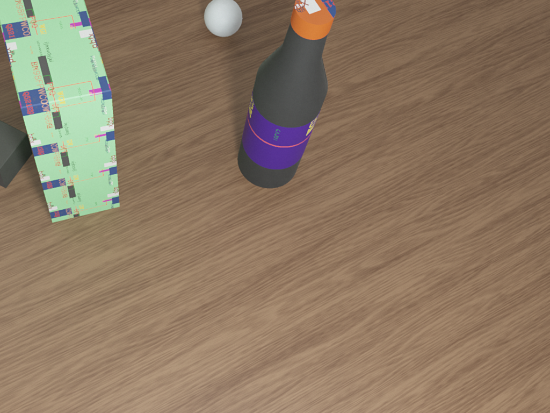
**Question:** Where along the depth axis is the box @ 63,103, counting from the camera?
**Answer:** Roughly 51.4 centimeters.

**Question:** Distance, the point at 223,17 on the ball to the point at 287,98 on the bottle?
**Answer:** Roughly 20.8 centimeters.

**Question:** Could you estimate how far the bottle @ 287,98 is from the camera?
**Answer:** Roughly 59.2 centimeters.

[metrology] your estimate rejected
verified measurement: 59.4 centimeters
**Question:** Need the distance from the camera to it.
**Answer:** 59.4 centimeters.

